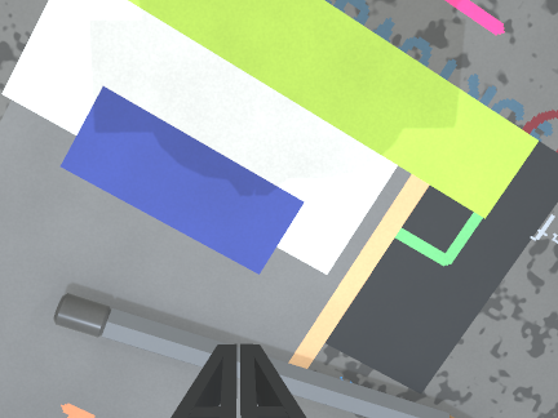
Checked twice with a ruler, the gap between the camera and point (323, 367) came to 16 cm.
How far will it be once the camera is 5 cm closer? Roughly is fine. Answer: 11 cm
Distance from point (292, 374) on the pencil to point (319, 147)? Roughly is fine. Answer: roughly 6 cm
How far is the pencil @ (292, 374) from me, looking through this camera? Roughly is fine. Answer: roughly 15 cm
